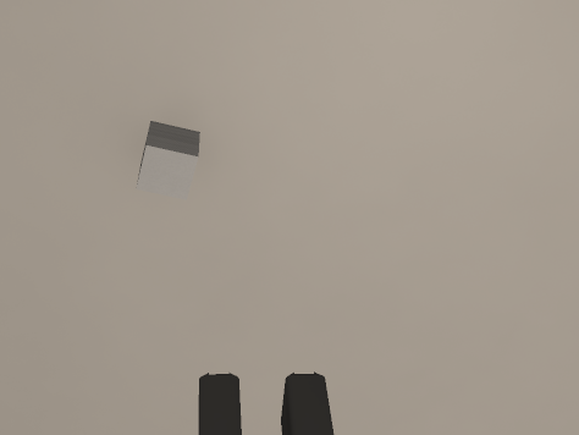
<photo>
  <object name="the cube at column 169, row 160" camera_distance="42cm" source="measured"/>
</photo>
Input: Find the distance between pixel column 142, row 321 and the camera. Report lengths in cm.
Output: Approximately 52cm.
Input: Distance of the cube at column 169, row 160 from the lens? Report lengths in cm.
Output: 42cm.
